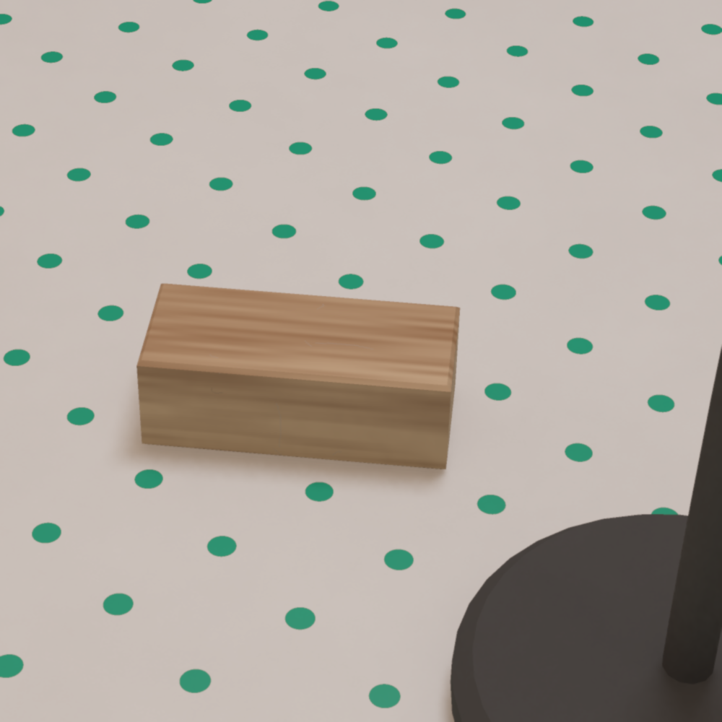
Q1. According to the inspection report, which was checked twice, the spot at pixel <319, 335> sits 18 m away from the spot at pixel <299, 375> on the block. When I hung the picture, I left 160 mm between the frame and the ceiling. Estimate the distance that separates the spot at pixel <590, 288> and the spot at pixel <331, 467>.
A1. approximately 120 mm

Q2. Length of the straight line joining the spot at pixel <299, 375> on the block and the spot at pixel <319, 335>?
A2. 18 m can't be right. It looks like about 18 mm.

